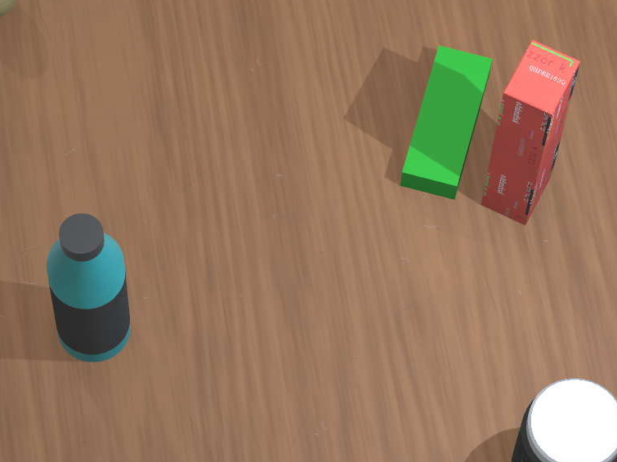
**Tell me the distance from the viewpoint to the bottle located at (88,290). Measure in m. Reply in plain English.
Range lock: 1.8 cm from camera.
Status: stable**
I think there's been a mix-up: it looks like 1.76 m, not 1.8 cm.

